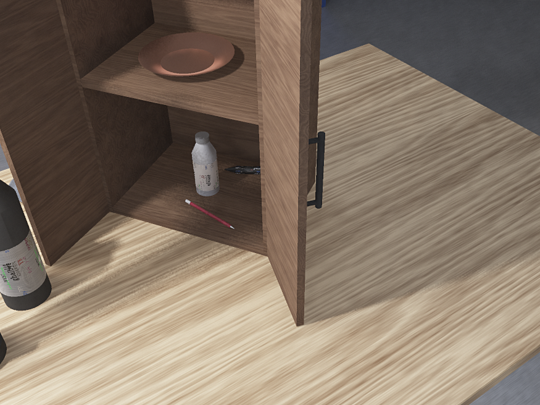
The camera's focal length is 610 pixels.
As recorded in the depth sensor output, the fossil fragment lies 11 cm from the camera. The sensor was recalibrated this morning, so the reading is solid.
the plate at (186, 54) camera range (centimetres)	119
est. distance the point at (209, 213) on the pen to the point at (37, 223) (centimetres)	34
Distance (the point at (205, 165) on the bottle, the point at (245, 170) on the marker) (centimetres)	13
